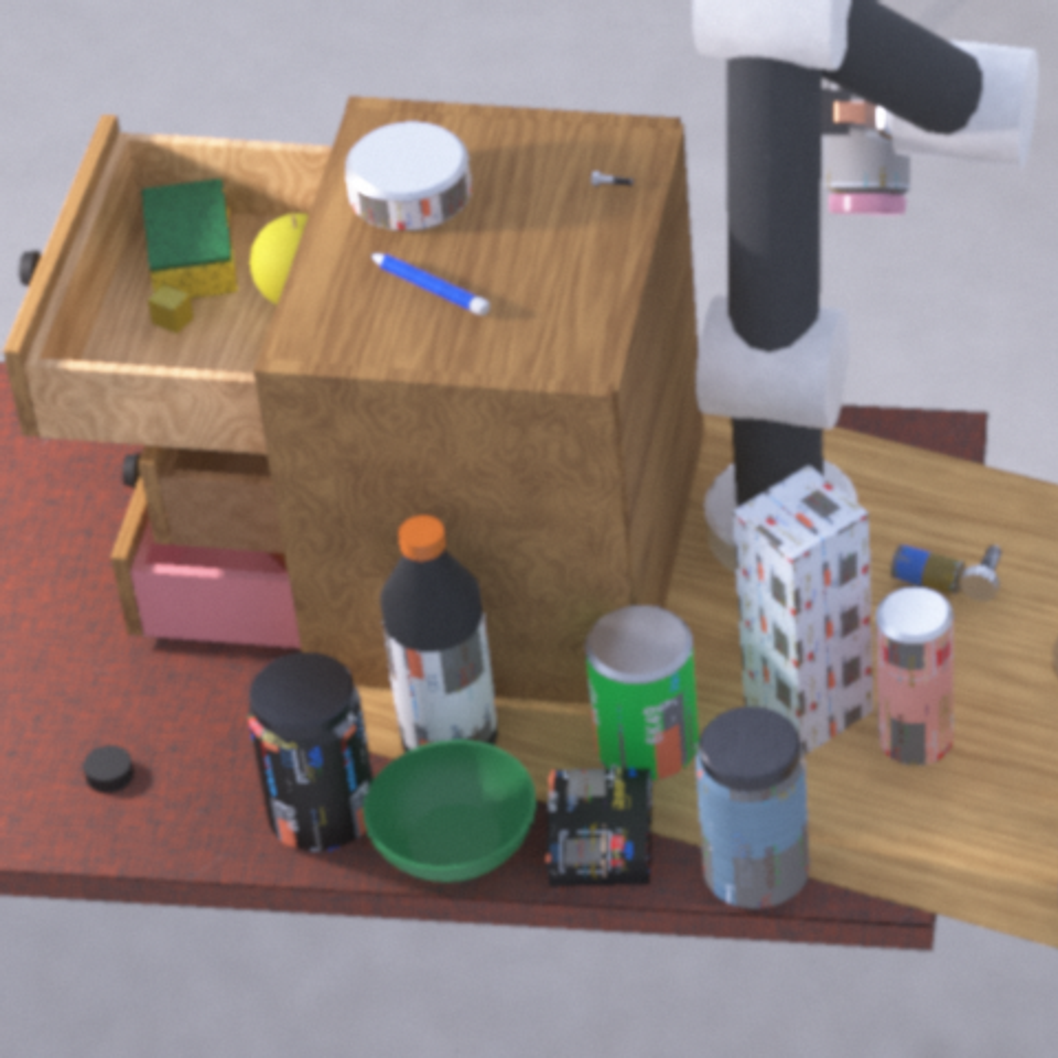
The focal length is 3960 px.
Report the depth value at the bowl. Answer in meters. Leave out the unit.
2.77
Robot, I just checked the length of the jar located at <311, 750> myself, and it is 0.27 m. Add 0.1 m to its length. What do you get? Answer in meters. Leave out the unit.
0.37
